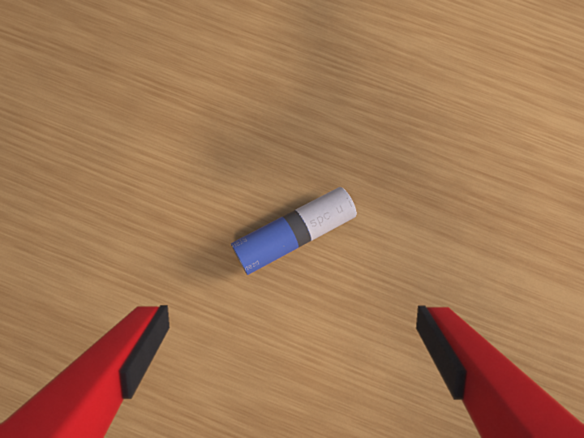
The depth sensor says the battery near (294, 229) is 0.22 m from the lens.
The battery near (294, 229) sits 0.22 m from the camera.
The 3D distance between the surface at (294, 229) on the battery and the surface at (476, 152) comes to 0.12 m.
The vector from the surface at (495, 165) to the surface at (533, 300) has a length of 0.08 m.
